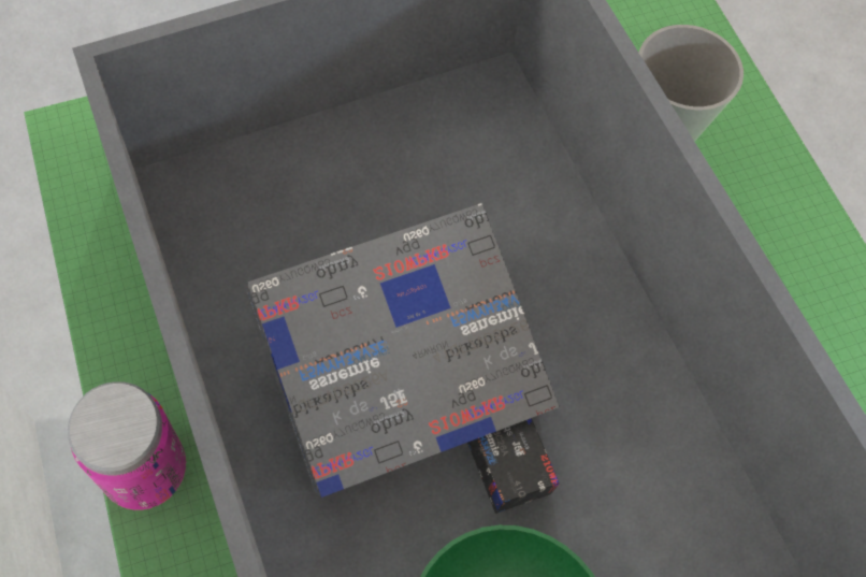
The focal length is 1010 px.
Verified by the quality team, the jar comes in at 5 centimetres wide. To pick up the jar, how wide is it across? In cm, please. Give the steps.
Actual size ≈ 5.0 cm (from the question)
There's nothing to calculate: the width is 5.0 cm.
